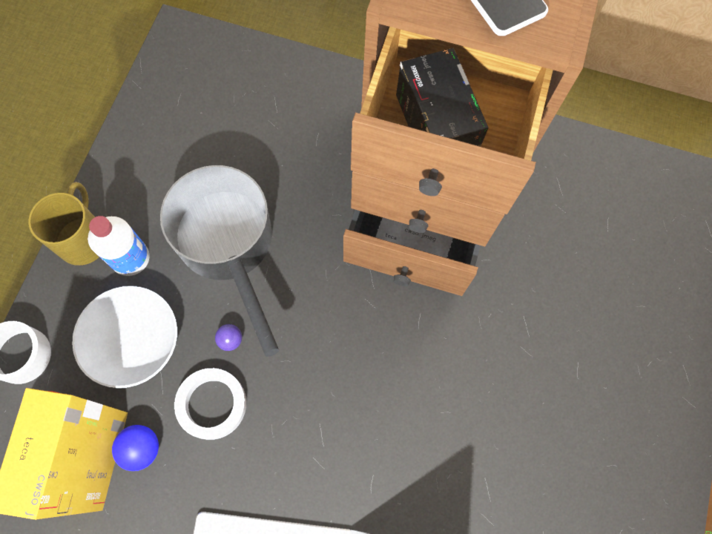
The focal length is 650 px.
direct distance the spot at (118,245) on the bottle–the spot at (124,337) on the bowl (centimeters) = 16
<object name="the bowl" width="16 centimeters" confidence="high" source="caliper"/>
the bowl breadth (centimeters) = 16
